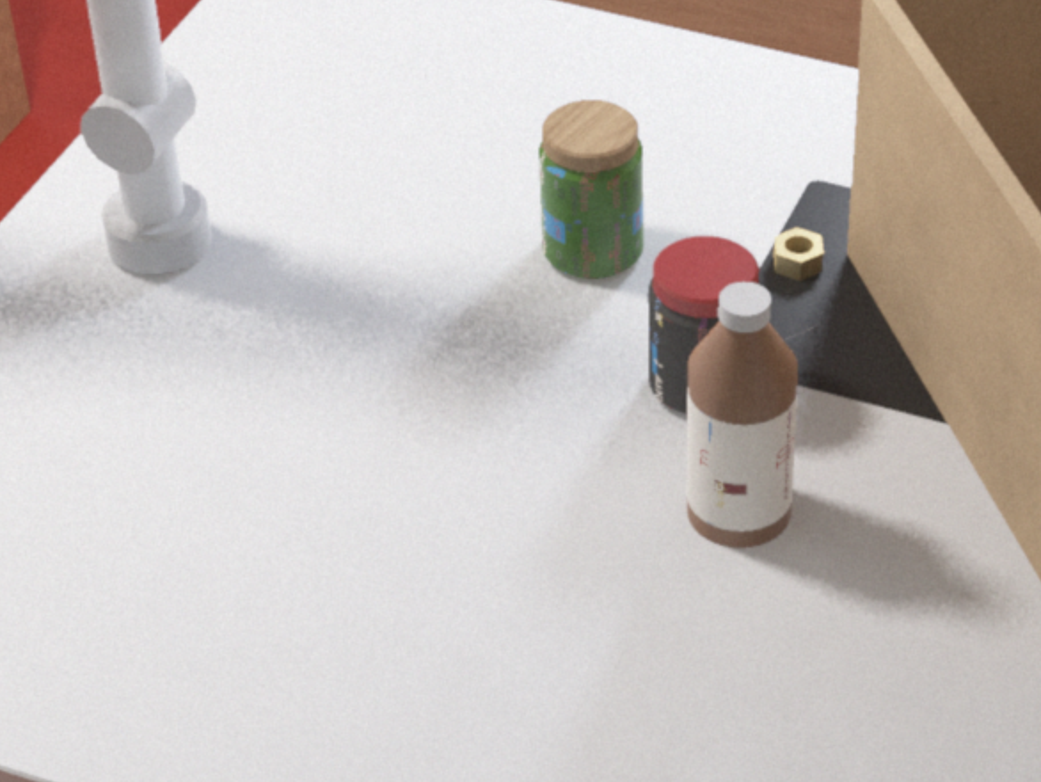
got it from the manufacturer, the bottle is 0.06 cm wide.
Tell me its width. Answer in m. It looks closer to 0.06 m, so I'd double-check that 0.06 cm.
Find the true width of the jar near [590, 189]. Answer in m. That'd be about 0.07 m.
